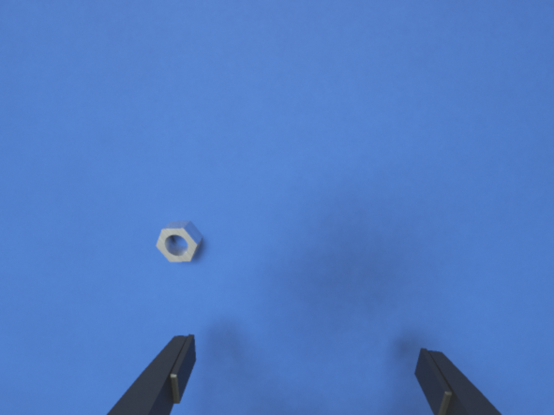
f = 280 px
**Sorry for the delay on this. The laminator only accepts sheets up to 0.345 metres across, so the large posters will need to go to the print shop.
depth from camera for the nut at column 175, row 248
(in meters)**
0.127

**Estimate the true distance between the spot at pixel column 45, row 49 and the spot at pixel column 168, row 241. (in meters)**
0.086

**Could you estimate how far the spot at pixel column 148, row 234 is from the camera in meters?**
0.13

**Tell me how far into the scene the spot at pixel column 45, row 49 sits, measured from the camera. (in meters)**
0.105

